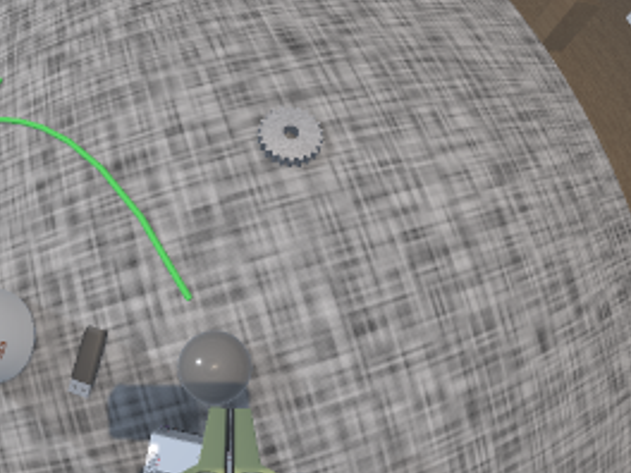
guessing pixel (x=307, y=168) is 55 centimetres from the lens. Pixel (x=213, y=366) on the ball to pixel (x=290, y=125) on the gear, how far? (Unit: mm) 174
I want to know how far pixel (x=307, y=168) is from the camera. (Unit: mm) 292
